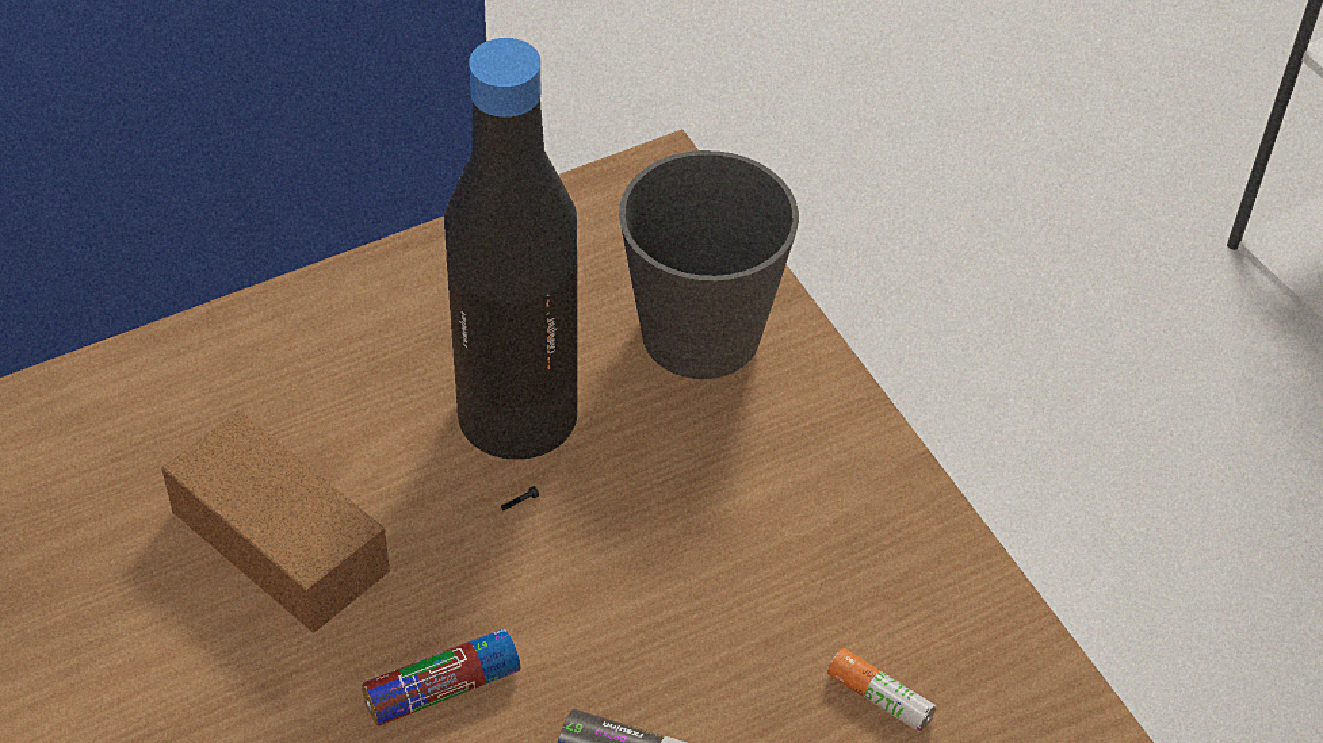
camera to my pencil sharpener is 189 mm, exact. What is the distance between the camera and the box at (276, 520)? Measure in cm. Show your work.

Actual size ≈ 10.8 cm
Endpoints: (192, 446), (362, 592)
Apparent size = √((362 − 192)² + (592 − 446)²) = 224 px
Focal length ≈ 2250 px
Distance from the camera = focal length × actual size ÷ apparent size = 2250 × 10.8 ÷ 224 = 108.5 cm
